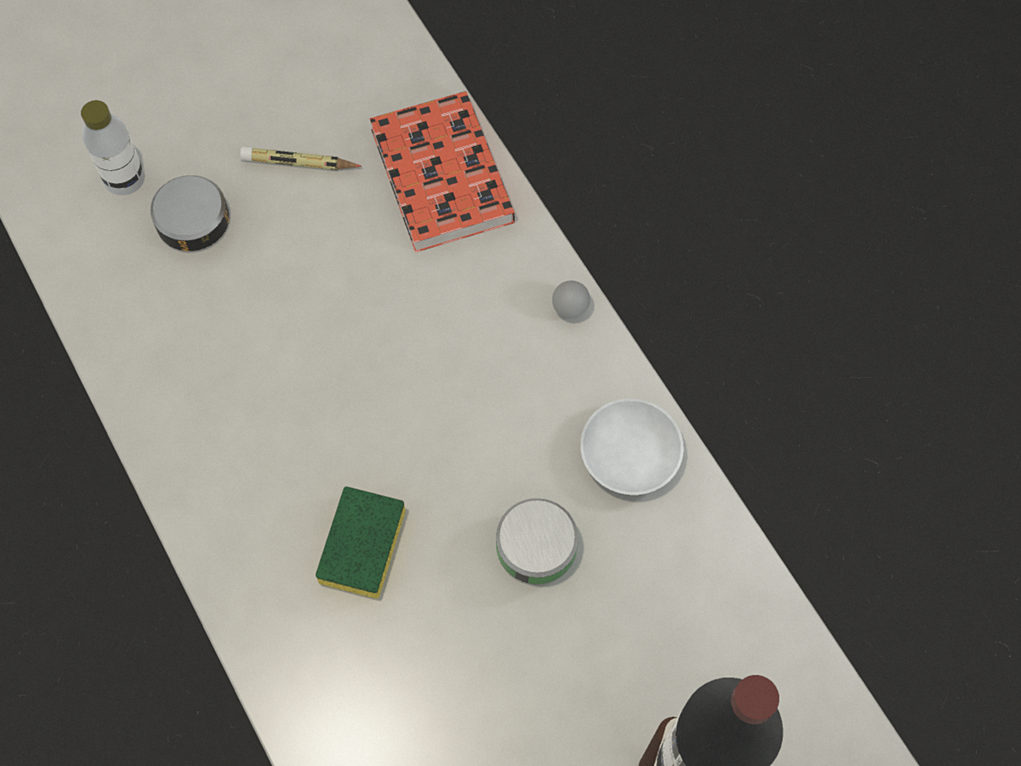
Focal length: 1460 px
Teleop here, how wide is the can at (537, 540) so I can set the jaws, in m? The width across the can at (537, 540) works out to 0.083 m.
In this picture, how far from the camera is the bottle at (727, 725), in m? In camera coordinates, the bottle at (727, 725) has a depth of 1.025 m.
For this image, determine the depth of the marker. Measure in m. The camera sees the marker at a depth of 1.702 m.
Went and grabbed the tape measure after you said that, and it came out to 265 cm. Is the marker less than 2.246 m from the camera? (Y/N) N
